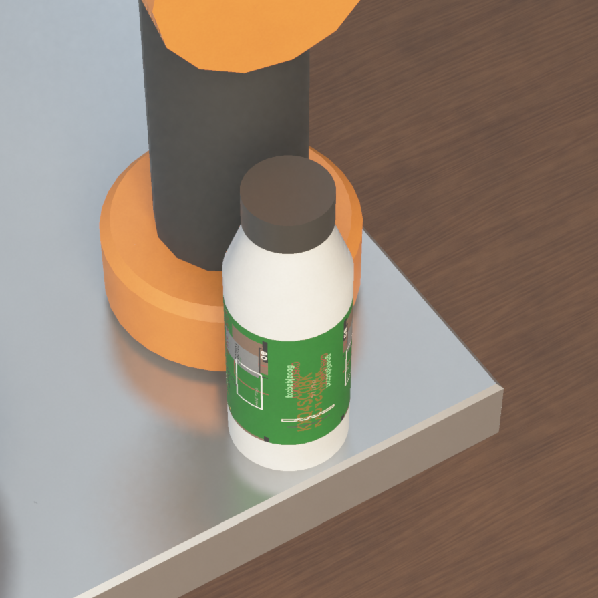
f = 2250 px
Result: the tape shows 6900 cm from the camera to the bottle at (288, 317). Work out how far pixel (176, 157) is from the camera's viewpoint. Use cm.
75.3 cm
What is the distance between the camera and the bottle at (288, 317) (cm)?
6900 cm can't be right. It looks like about 71.4 cm.
